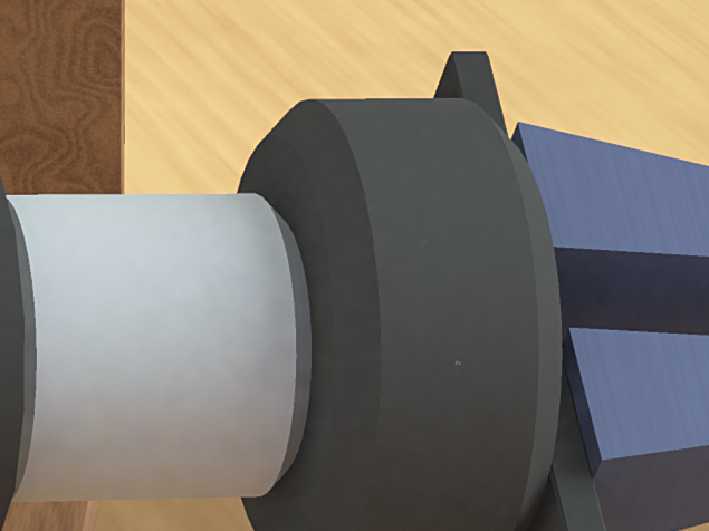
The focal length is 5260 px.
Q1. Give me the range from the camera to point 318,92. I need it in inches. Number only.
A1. 56.6

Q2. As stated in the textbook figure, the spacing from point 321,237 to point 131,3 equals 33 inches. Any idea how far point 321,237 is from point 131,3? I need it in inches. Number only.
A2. 33

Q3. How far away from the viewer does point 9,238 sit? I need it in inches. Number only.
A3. 27.1

